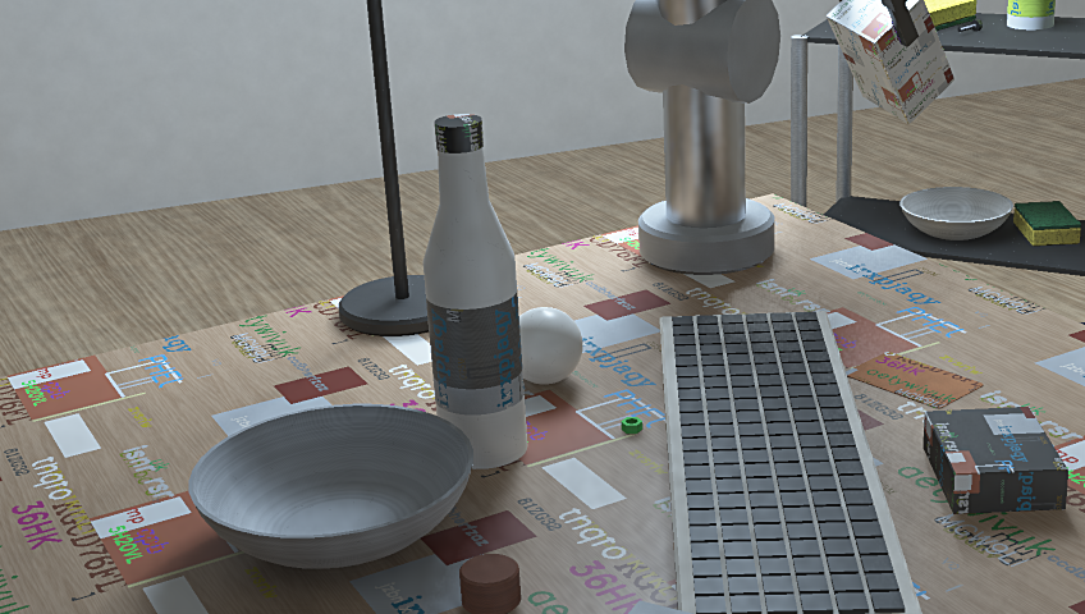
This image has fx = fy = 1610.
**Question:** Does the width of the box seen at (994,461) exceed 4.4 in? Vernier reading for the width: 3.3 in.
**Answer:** no

